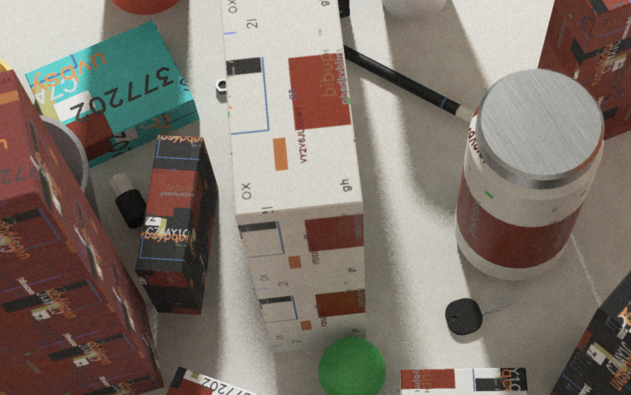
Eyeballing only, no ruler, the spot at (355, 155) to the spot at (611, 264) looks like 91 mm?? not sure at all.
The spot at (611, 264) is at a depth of 687 mm.
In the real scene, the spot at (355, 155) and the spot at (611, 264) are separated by 262 mm, point to point.
